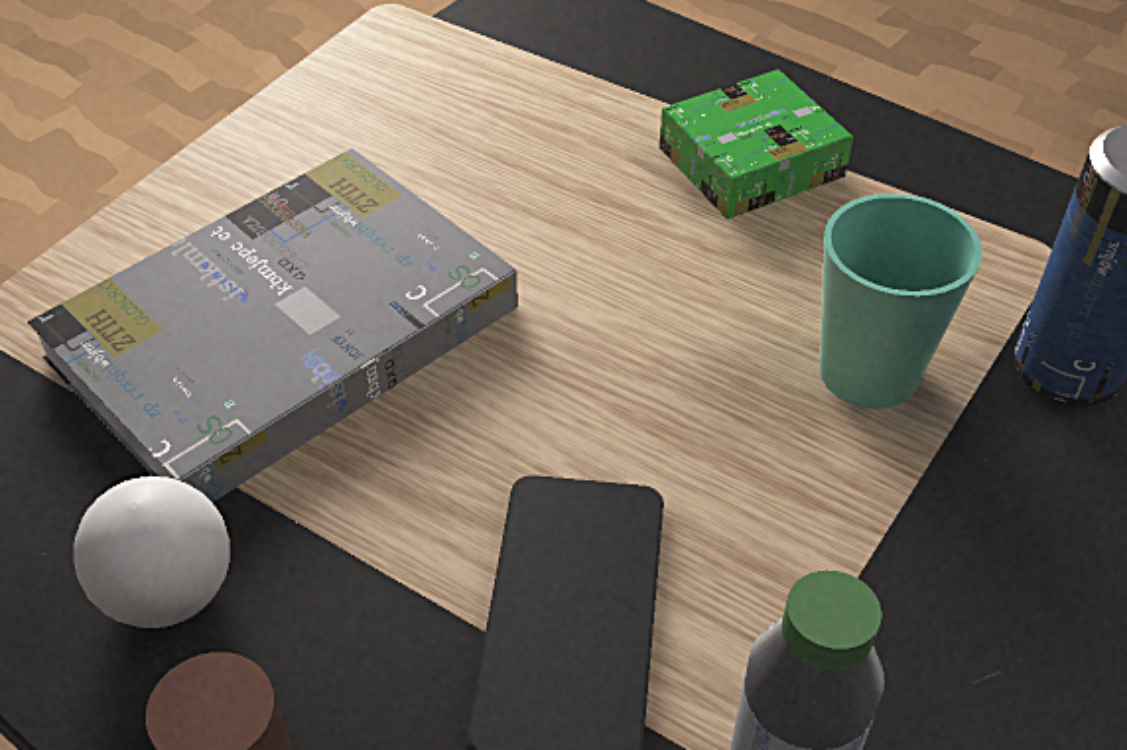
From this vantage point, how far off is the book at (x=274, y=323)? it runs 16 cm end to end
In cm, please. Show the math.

Actual size = 16.0 cm (as stated)
Opposite edges: (103, 422), (435, 210)
Size in pixels = sqrt((435 - 103)**2 + (422 - 210)**2) = 394 px
Focal length ~ 1320 px
Depth = focal length * actual size / size in pixels = 1320 * 16.0 / 394 = 53.6 cm
